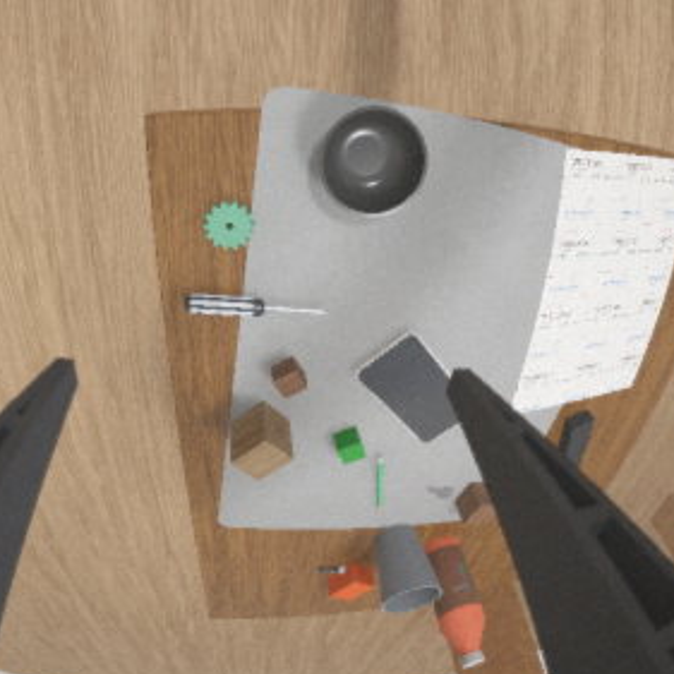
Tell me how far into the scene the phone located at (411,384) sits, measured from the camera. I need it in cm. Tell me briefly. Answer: 44.7 cm or so.
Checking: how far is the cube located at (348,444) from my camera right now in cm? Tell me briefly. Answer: About 45.6 cm from the camera.
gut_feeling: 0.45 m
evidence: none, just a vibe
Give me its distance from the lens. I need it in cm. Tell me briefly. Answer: Around 45.6 cm.
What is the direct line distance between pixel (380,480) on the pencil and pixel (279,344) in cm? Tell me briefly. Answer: My estimate is 22.8 cm.
